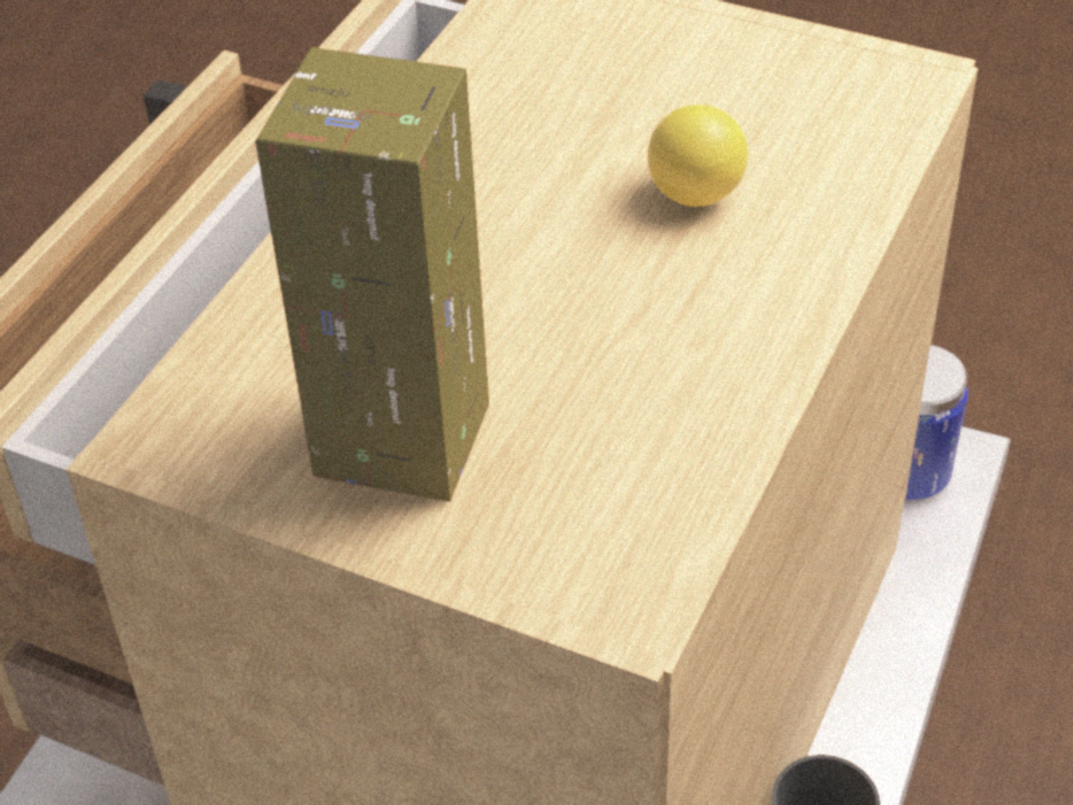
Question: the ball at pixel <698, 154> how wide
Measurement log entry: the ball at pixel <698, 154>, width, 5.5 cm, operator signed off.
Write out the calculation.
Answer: Physical span ~ 5.5 cm (as stated)
No estimate is needed, so the answer is 5.5 cm.
